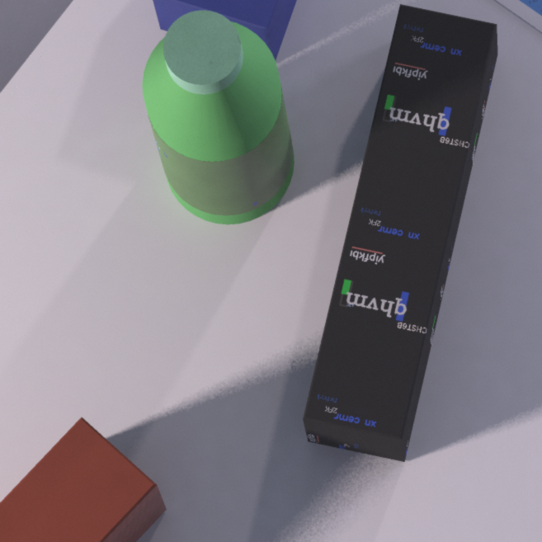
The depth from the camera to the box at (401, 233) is 1.96 metres.
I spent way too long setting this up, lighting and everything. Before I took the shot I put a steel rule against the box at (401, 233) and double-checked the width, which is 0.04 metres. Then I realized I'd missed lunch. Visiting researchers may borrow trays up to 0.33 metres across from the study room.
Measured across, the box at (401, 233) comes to 0.04 metres.
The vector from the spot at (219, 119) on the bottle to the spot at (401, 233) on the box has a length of 0.1 metres.
